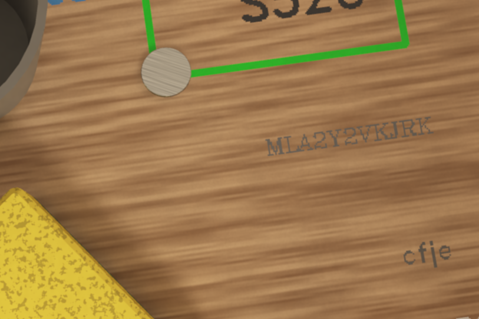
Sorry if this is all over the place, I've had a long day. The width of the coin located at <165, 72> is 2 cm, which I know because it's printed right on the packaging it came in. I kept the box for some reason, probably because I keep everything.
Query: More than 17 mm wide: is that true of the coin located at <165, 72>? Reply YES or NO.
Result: YES
